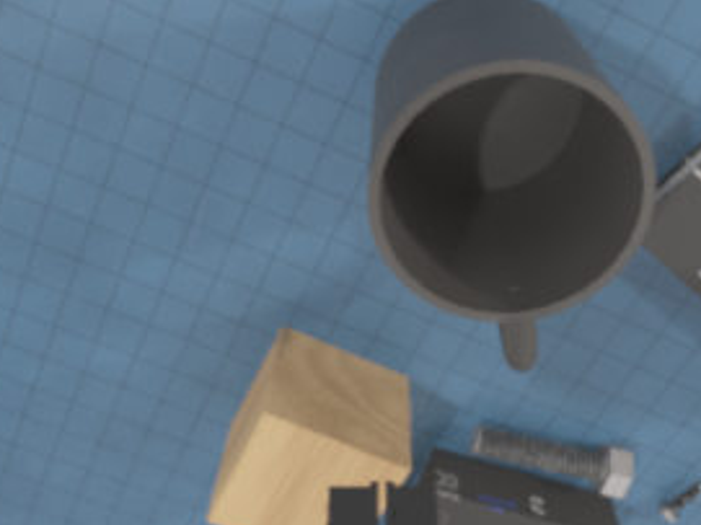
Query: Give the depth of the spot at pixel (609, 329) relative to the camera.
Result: 332 millimetres
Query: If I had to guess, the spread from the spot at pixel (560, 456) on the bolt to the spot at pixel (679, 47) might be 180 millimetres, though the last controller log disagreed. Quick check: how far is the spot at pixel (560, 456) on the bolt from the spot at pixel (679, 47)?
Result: 164 millimetres
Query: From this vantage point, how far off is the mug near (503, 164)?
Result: 298 millimetres
